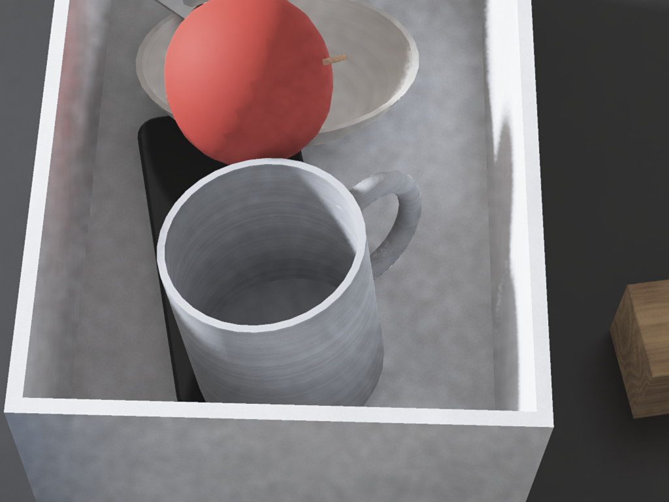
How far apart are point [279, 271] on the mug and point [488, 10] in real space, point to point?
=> ~17.6 cm
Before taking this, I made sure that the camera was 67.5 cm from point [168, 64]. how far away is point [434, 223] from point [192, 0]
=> ~17.5 cm
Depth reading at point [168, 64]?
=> 67.5 cm
